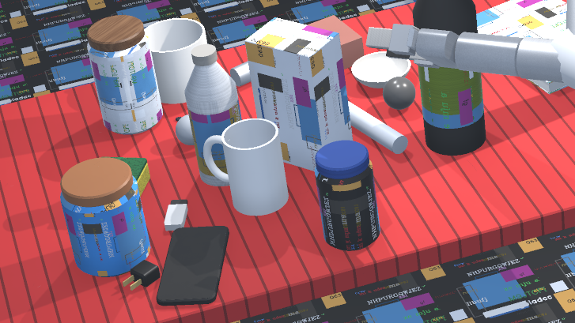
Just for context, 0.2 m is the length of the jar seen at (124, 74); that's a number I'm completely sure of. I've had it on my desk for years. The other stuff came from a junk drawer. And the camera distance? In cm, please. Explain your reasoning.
Physical span ~ 20.0 cm (given)
Edge pixels: (112, 16), (135, 133)
Span in the image = sqrt((135 - 112)**2 + (133 - 16)**2) = 119 px
Focal length ~ 1760 px
Depth = focal length * physical span / span in the image = 1760 * 20.0 / 119 = 295.8 cm
